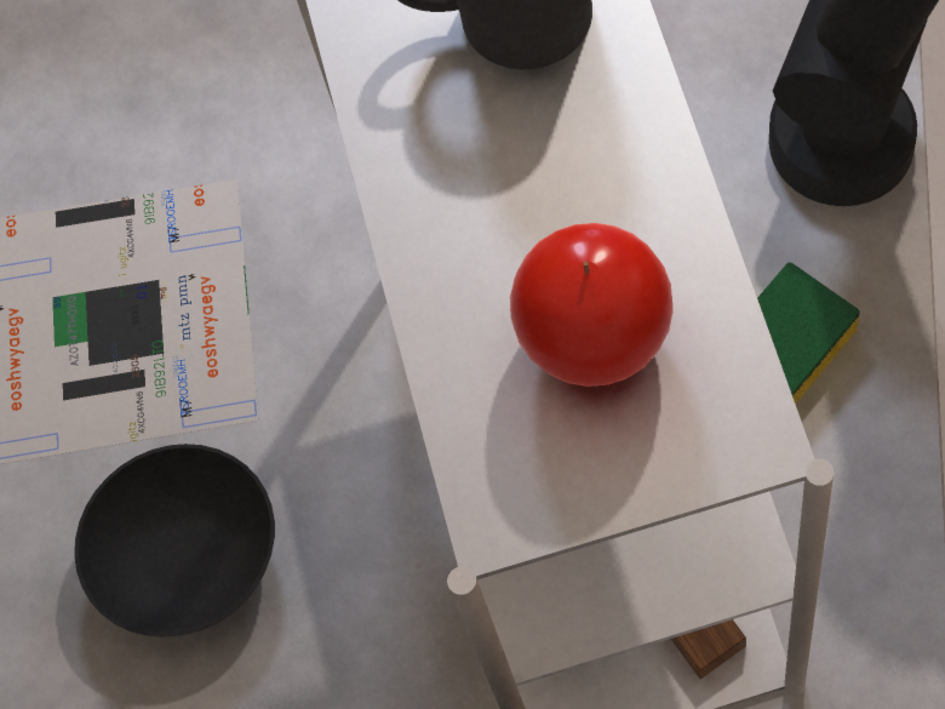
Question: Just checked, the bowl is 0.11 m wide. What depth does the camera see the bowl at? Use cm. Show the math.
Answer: Actual span: about 11.0 cm (given)
Edge pixels: (102, 613), (248, 467)
Apparent span = sqrt((248 - 102)^2 + (613 - 467)^2) = 206 px
Focal length: about 2050 px
Distance from the camera = focal length * actual span / apparent span = 2050 * 11.0 / 206 = 109.5 cm
